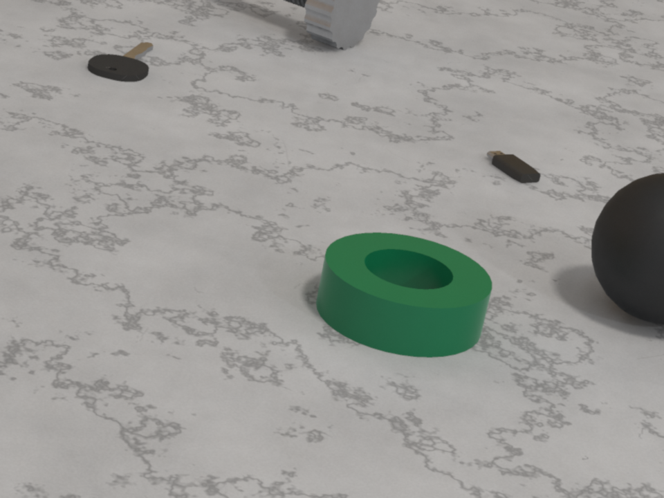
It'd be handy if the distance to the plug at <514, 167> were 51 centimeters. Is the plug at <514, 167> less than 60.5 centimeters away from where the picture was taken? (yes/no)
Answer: no
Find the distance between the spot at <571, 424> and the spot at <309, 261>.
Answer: approx. 12.9 centimeters
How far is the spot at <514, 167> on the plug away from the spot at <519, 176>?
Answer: approx. 0.6 centimeters
